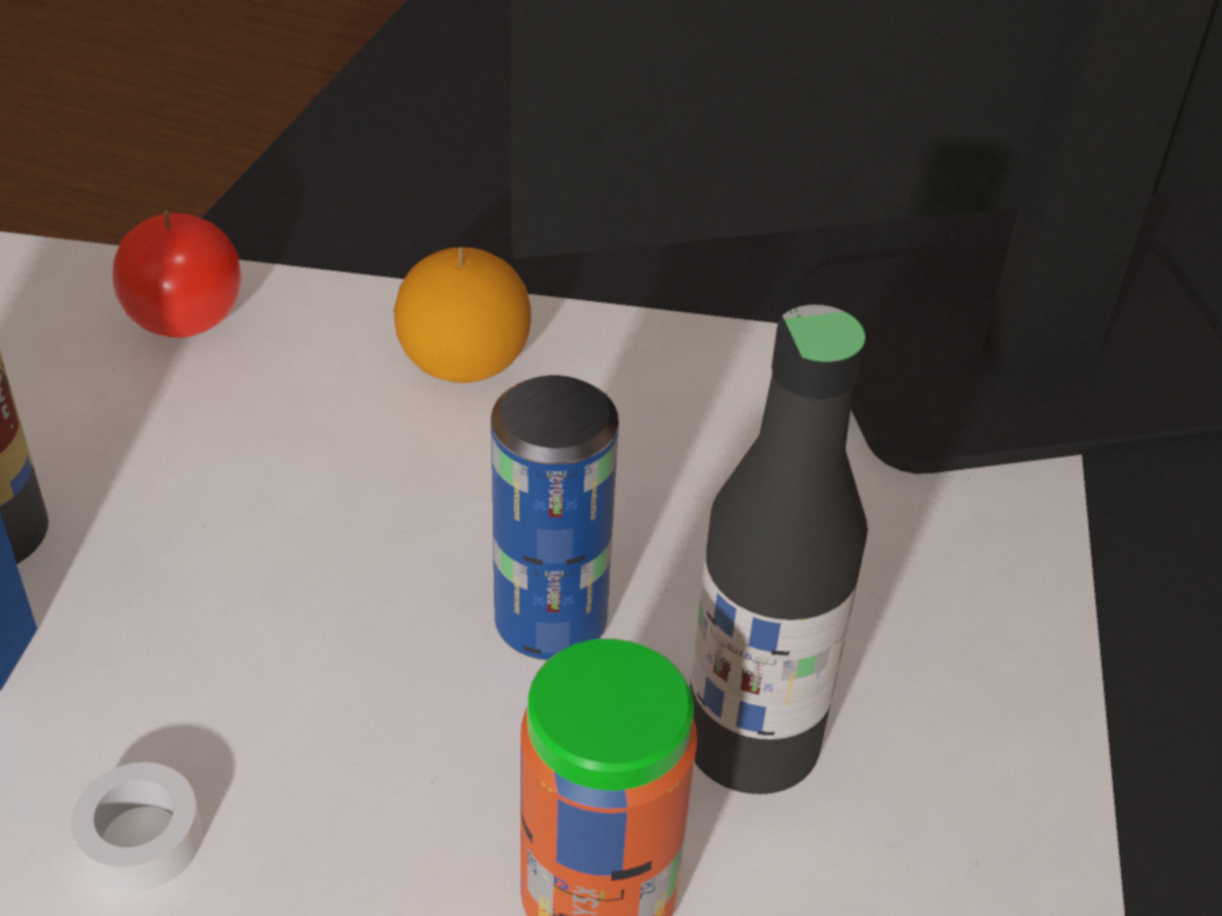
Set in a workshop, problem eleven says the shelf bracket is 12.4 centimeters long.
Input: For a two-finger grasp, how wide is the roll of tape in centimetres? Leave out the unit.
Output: 4.9
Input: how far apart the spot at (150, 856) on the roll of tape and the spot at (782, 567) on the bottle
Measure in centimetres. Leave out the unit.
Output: 27.6
